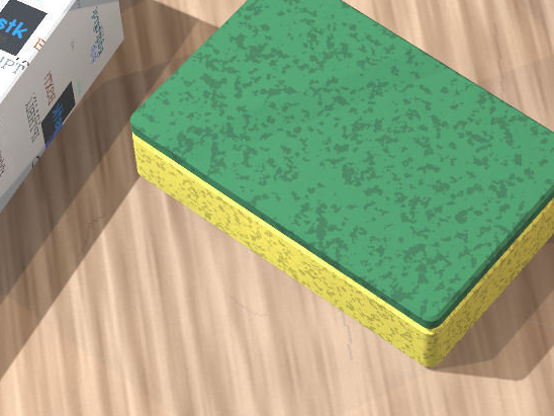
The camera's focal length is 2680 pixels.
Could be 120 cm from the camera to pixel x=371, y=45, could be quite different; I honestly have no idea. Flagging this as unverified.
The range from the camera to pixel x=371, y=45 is 77.9 cm.
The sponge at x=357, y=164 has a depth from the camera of 75.7 cm.
